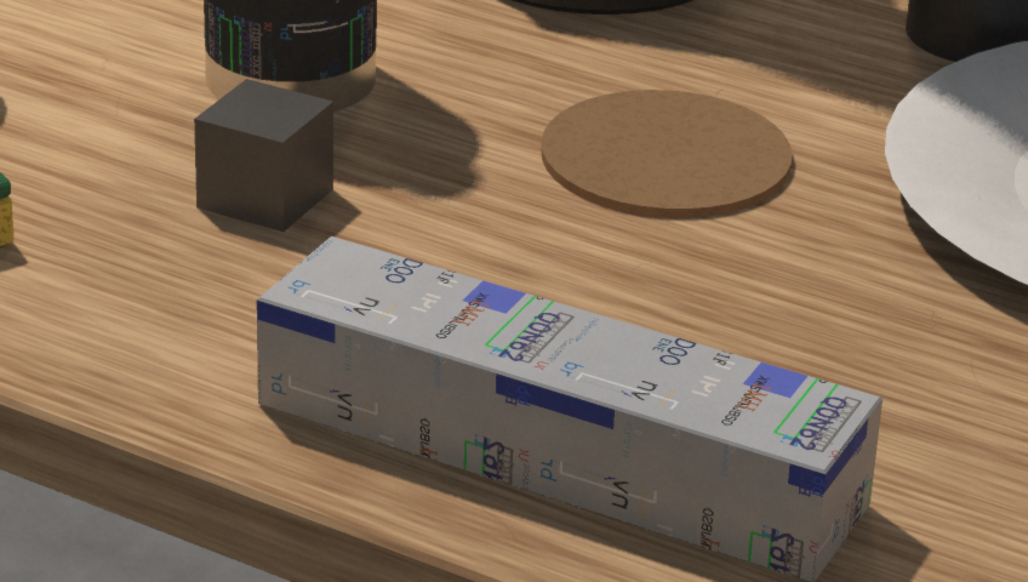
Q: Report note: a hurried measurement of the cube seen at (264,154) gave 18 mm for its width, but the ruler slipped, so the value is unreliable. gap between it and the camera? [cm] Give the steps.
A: Real size ≈ 5.0 cm
Edges: (195, 155), (332, 155)
Size in the image = 332 - 195 = 137 px
Focal length ≈ 2870 px
Distance = focal length × real size / size in the image = 2870 × 5.0 / 137 = 104.7 cm
